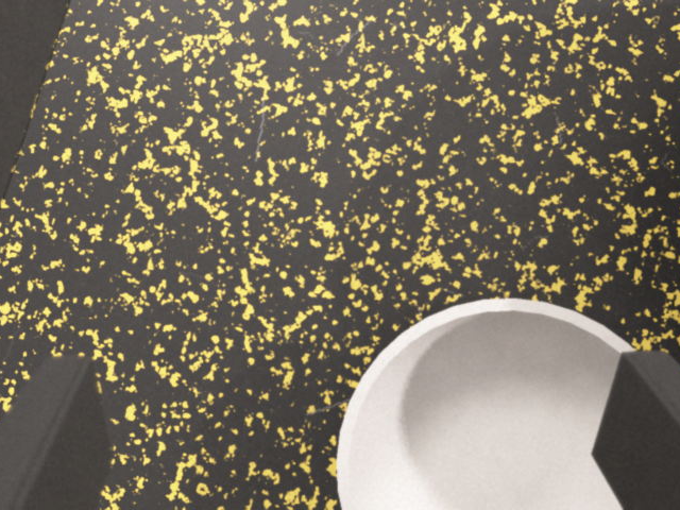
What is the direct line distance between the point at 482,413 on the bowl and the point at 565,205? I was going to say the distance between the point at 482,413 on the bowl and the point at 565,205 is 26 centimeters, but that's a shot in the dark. 6.5 centimeters
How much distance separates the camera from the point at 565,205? 18.2 centimeters
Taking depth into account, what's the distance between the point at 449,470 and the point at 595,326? 5.7 centimeters
